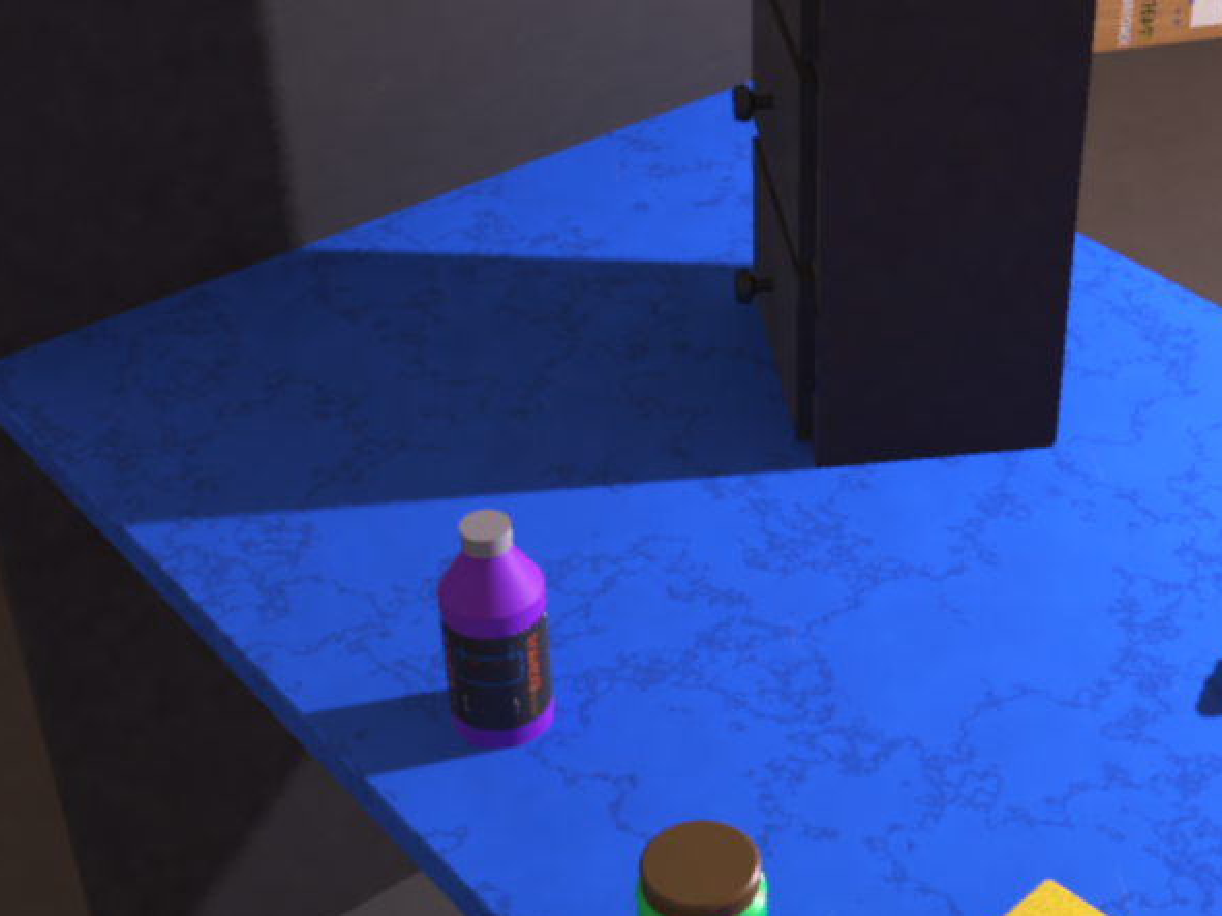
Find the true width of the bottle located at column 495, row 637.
around 0.2 ft
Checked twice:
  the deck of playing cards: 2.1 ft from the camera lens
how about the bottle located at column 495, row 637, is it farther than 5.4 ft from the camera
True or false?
false
